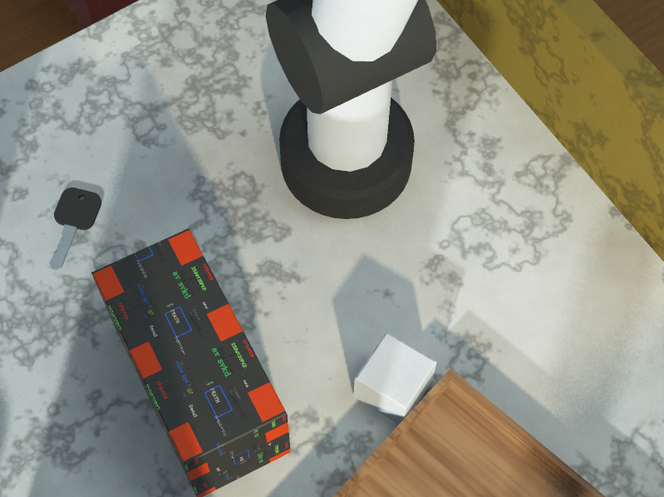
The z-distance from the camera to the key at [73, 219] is 78.4cm.
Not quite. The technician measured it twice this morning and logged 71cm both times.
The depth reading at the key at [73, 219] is 71cm.
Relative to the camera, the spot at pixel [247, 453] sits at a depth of 61.5cm.
